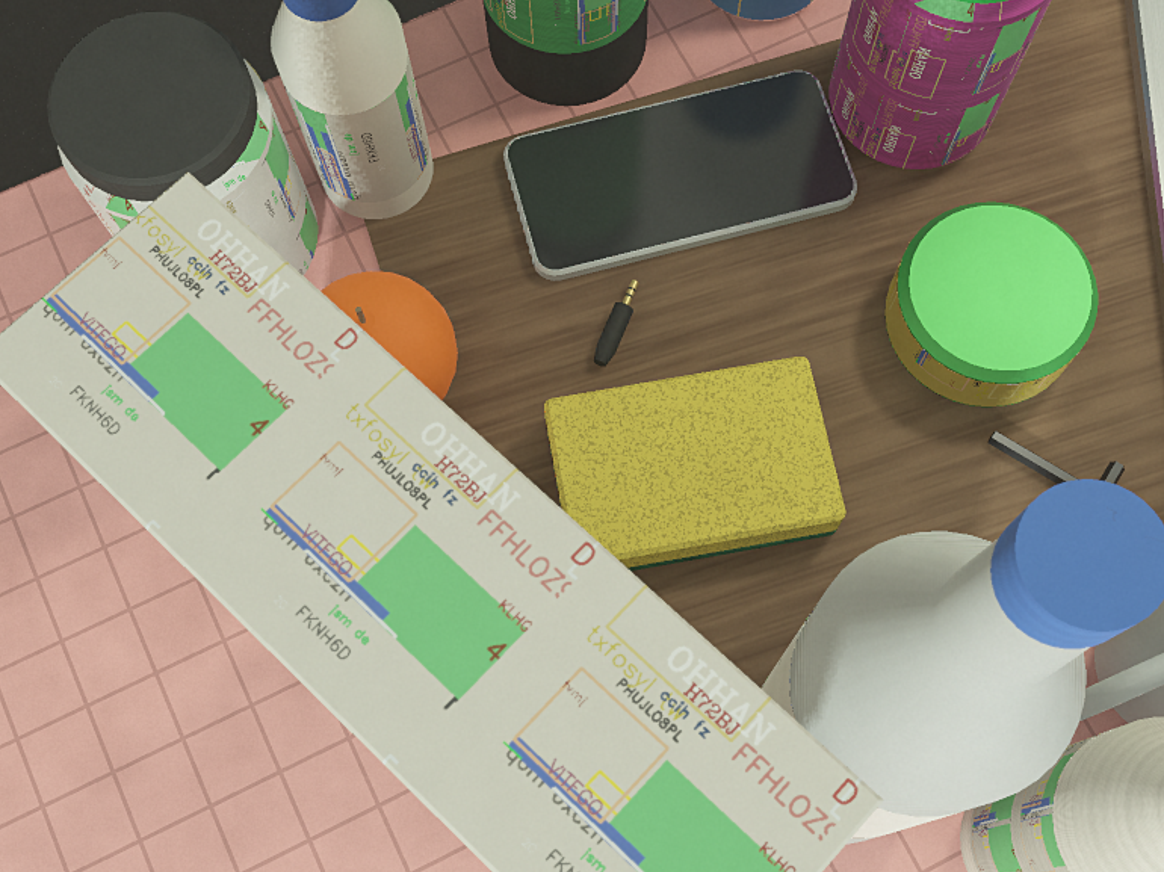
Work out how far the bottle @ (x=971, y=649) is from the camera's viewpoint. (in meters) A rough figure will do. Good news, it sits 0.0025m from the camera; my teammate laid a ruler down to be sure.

Roughly 0.29m. The 0.0025m figure must have the wrong number or unit.

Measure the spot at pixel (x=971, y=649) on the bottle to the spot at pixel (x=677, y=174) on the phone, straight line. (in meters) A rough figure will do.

approximately 0.37m

